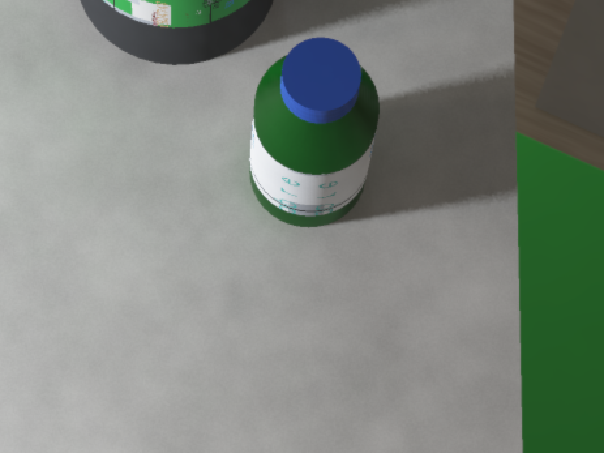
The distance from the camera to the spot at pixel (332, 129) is 90.3 cm.
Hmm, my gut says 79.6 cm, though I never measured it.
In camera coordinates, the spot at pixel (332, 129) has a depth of 90.3 cm.
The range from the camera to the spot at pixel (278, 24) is 101.4 cm.
